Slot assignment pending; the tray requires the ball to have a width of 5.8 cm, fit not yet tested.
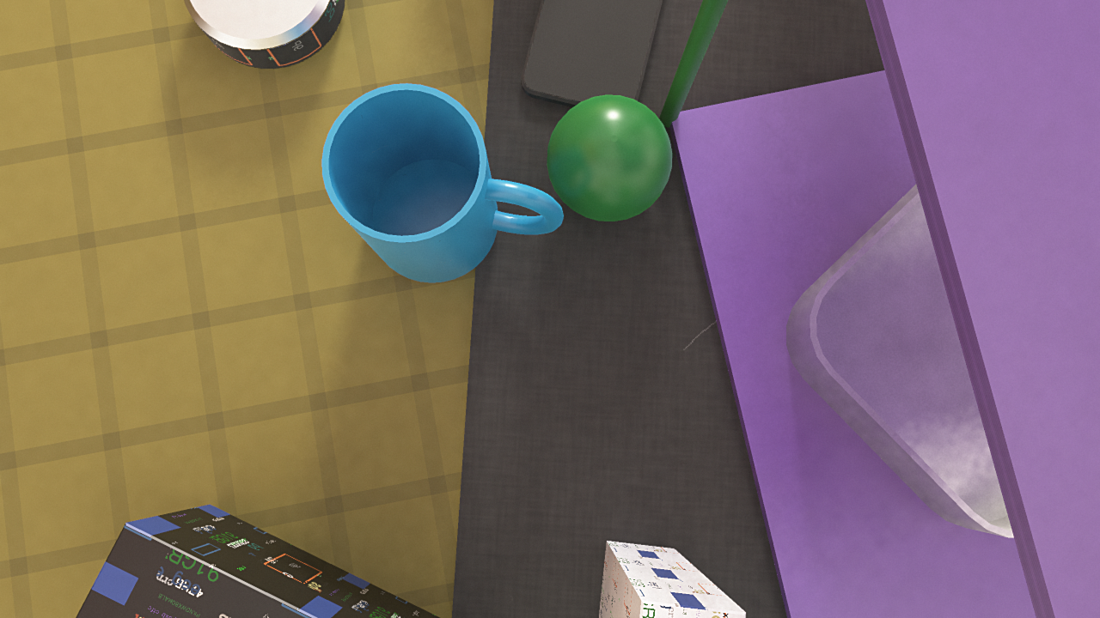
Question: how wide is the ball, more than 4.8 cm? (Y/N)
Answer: Y

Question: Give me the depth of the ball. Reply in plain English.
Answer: The ball has a depth from the camera of 44 cm.

